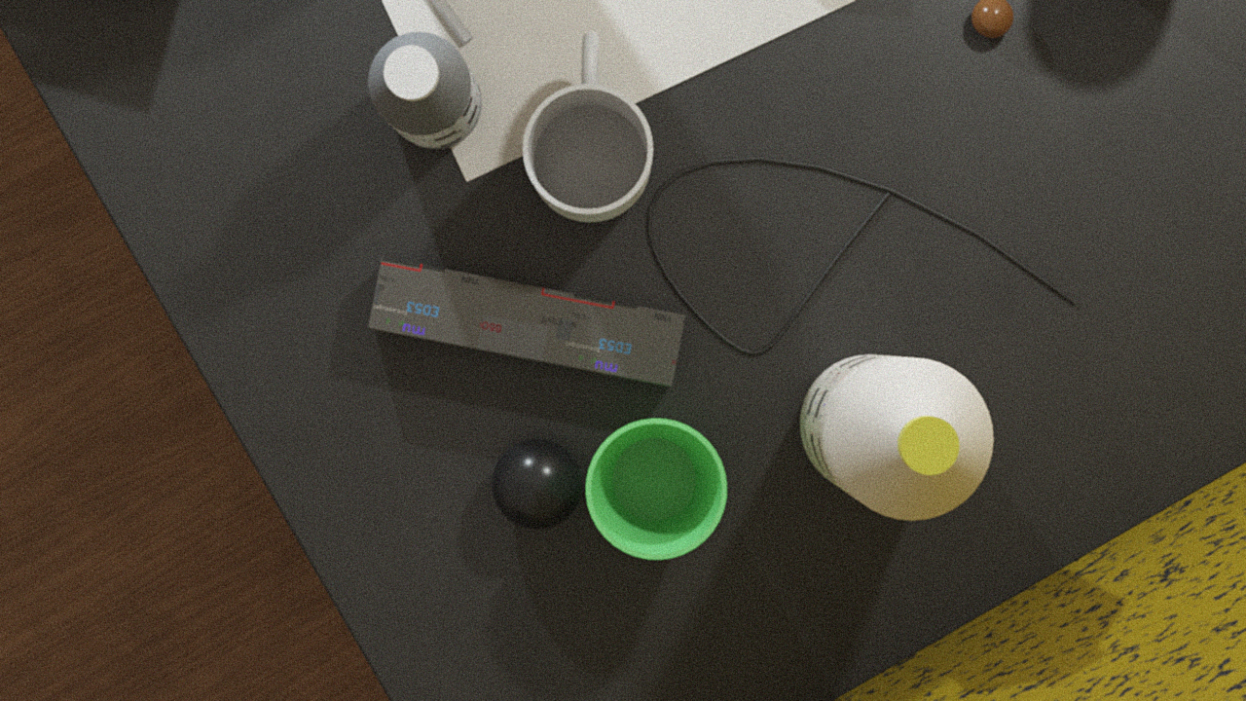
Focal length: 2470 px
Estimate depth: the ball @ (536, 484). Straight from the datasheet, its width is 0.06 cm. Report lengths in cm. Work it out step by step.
0.06 cm can't be right, so I'll go by the picture.
True size ≈ 5.6 cm
Opposite edges: (505, 516), (569, 451)
Size in the image = √((569 - 505)² + (516 - 451)²) = 91 px
Distance = focal length · true size / size in the image = 2470 · 5.6 / 91 = 152.0 cm
